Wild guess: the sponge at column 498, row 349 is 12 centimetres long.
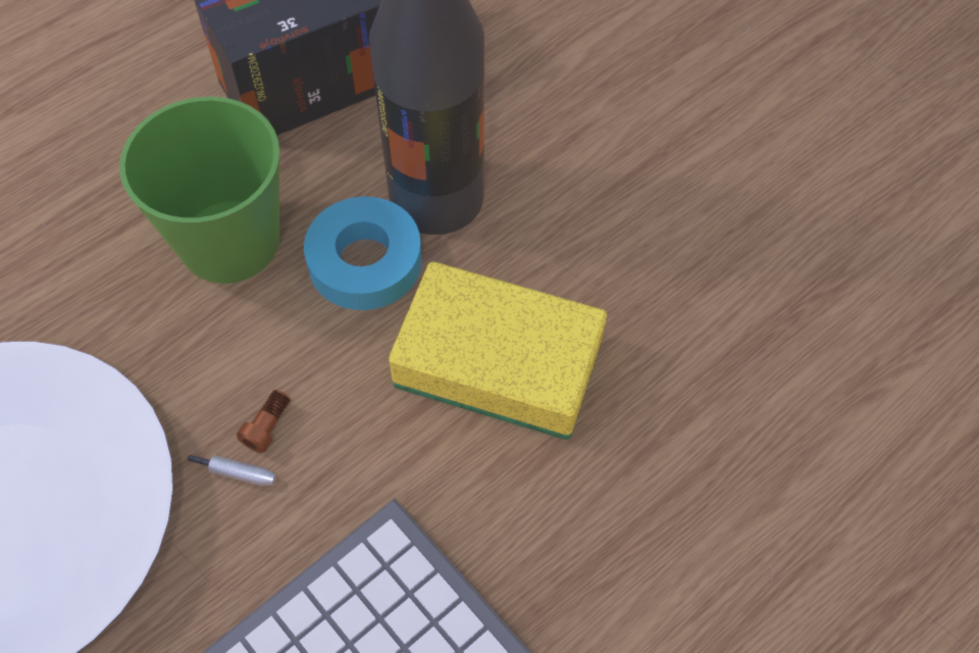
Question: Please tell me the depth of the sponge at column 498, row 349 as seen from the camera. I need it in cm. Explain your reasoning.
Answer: Real size: about 10.6 cm
Endpoints: (405, 320), (590, 376)
Size in the image = sqrt((590 - 405)^2 + (376 - 320)^2) = 193 px
Focal length: about 1100 px
Distance from the camera = focal length * real size / size in the image = 1100 * 10.6 / 193 = 60.4 cm
